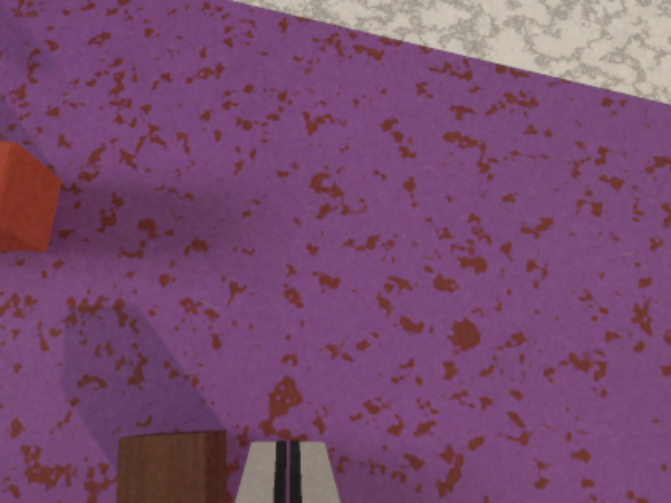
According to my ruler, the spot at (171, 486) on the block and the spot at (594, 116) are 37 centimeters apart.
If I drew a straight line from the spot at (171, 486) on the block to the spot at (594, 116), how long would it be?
Straight-line distance, the spot at (171, 486) on the block to the spot at (594, 116): 37 centimeters.
